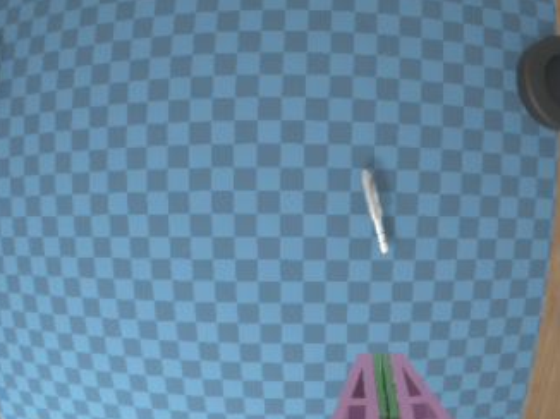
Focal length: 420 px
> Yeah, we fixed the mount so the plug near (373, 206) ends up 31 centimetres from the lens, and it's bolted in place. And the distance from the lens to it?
31 centimetres.
